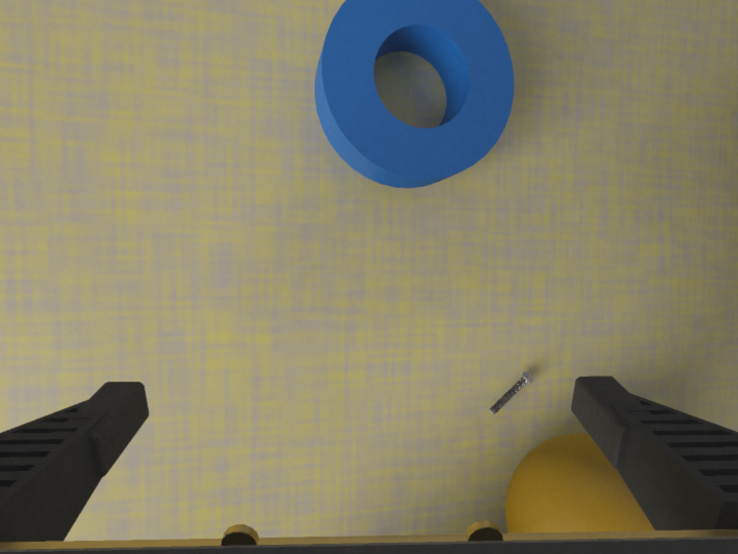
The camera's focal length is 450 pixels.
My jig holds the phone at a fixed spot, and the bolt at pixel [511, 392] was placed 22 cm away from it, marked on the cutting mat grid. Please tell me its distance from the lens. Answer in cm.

That's 22 centimeters.

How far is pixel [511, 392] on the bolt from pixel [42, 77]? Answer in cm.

I get 23.9 centimeters.

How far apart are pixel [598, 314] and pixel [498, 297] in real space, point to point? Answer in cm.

I get 5.7 centimeters.

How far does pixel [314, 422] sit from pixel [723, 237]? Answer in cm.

It comes to 24.1 centimeters.

